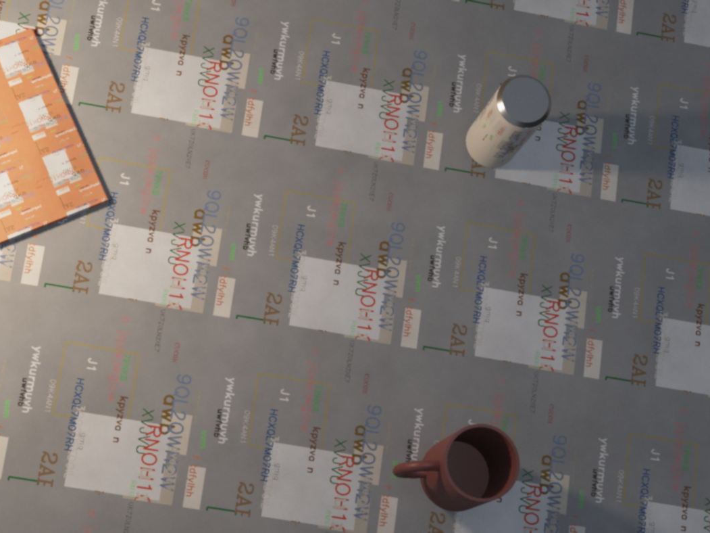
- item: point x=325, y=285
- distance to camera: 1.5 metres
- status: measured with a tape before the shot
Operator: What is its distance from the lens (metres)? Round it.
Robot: 1.5 metres
